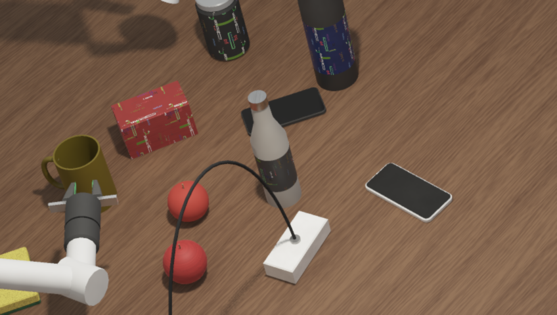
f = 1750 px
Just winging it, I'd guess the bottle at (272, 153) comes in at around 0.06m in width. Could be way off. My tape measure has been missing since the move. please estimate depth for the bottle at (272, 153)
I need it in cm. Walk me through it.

Physical size: about 5.8 cm
Edges: (253, 153), (288, 144)
Apparent size = sqrt((288 - 253)^2 + (153 - 144)^2) = 36 px
Distance from the camera = focal length * physical size / apparent size = 1750 * 5.8 / 36 = 281.9 cm
